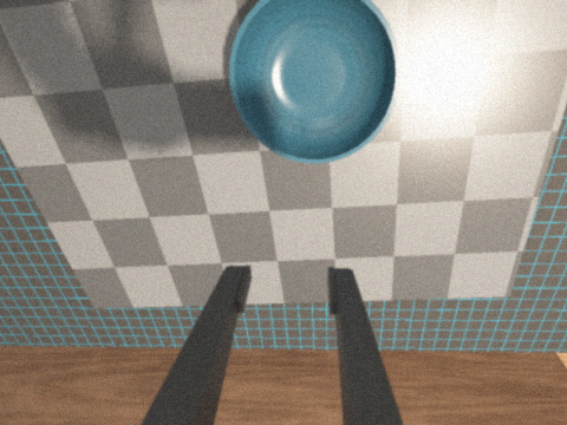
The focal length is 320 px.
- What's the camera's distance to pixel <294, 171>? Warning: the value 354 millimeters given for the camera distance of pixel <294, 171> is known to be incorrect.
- 268 millimeters
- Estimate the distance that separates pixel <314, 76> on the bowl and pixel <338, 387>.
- 520 millimeters
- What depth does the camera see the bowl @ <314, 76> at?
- 226 millimeters
